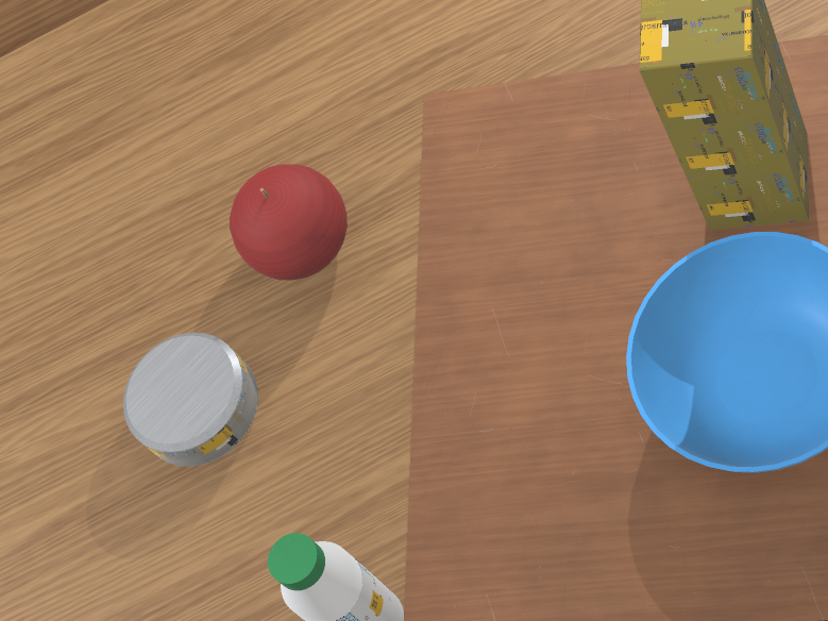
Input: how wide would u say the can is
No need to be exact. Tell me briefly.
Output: About 0.08 m.
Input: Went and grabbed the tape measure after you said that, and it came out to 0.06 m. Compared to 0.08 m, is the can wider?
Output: no
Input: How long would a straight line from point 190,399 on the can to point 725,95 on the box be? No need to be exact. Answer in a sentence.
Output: It comes to 0.3 m.
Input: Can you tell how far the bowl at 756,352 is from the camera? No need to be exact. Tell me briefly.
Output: Depth: 0.9 m.
